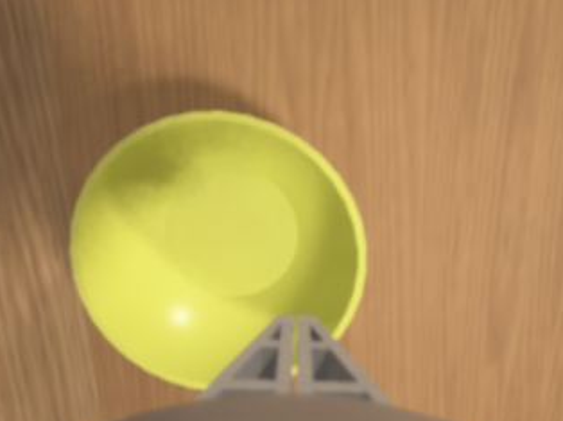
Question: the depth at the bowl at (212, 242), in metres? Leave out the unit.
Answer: 0.236

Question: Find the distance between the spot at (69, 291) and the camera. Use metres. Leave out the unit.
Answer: 0.251

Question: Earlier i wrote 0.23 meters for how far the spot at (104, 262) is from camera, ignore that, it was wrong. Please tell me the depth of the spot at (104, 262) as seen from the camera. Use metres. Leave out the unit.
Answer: 0.217

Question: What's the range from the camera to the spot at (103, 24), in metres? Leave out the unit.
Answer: 0.218

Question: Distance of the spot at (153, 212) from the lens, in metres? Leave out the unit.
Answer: 0.23

